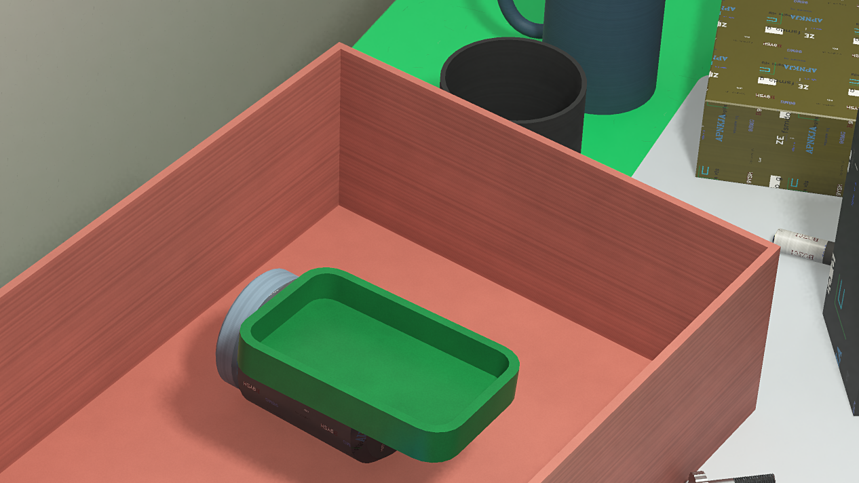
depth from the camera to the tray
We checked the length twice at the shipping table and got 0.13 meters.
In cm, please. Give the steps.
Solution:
True size = 13.0 cm (your figure)
Opposite edges: (263, 305), (493, 419)
Size in pixels = √((493 − 263)² + (419 − 305)²) = 257 px
Focal length ≈ 2580 px
Depth = focal length × true size ÷ size in pixels = 2580 × 13.0 ÷ 257 = 130.5 cm
